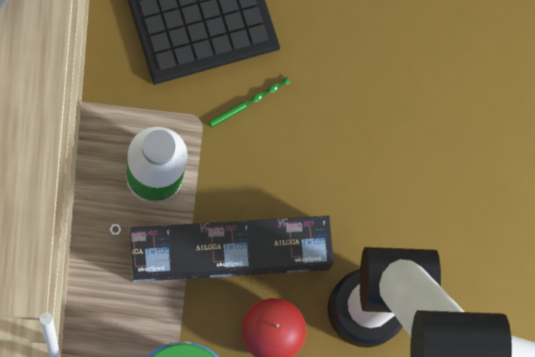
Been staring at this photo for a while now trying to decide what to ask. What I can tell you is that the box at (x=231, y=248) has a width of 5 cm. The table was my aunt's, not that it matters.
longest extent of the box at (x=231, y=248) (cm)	19
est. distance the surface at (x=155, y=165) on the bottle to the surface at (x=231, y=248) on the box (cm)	12
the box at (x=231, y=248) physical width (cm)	5
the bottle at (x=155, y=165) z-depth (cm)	155
